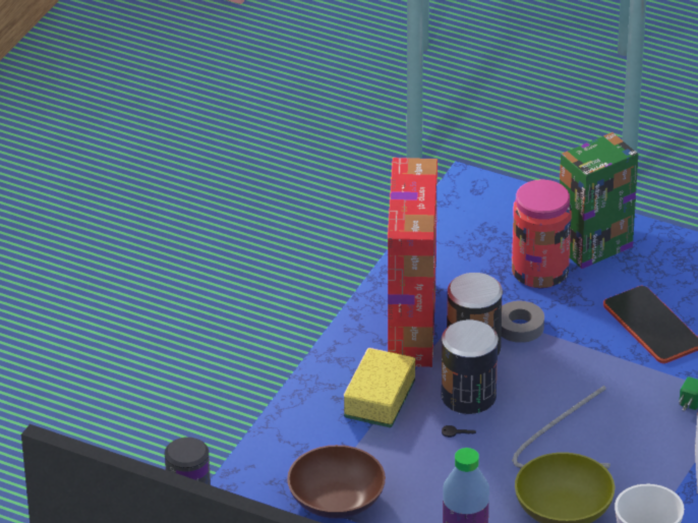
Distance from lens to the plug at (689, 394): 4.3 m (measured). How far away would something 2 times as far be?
8.6 m
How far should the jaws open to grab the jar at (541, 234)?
0.08 m
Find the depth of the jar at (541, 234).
4.45 m
